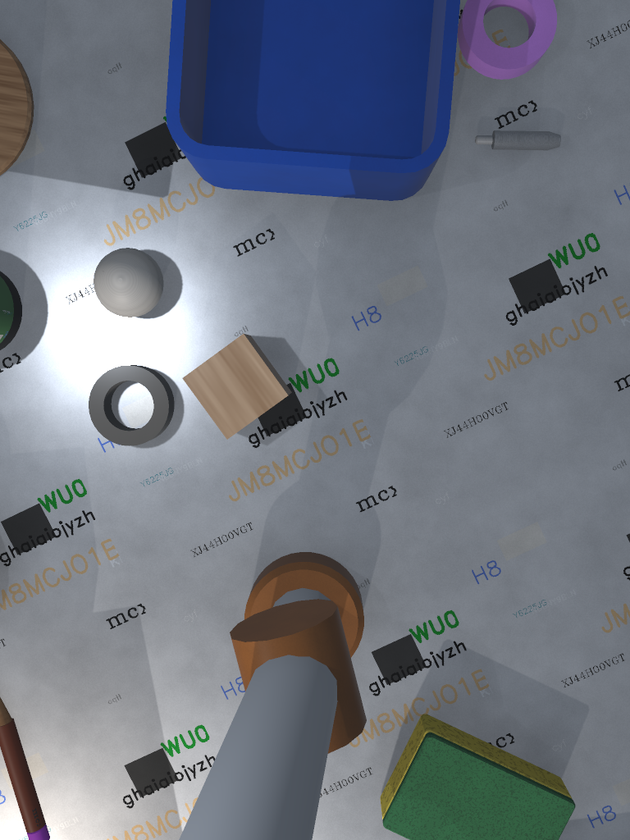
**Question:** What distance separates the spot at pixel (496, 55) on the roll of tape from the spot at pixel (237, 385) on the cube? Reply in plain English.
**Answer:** My estimate is 256 mm.

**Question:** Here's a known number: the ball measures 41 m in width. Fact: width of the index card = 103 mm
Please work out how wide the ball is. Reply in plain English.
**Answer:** About 41 mm, going by the photo. Is 41 m a typo?

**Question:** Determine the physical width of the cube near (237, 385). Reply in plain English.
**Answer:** roughly 48 mm

